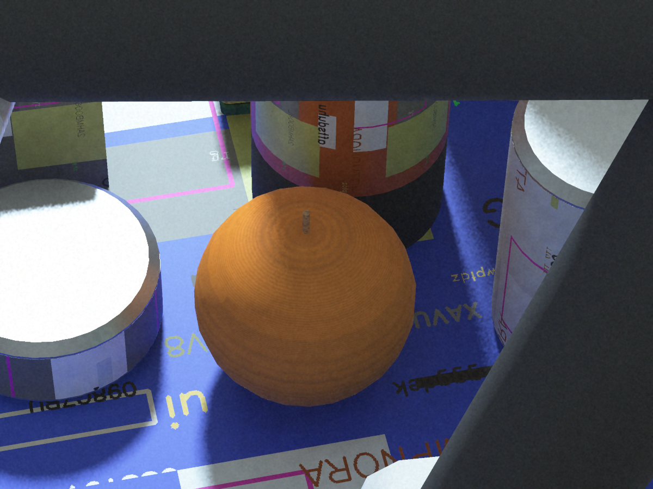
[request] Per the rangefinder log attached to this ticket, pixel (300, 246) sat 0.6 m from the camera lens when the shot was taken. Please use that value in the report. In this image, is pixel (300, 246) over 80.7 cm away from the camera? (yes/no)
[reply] No.
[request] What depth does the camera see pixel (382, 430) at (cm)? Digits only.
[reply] 63
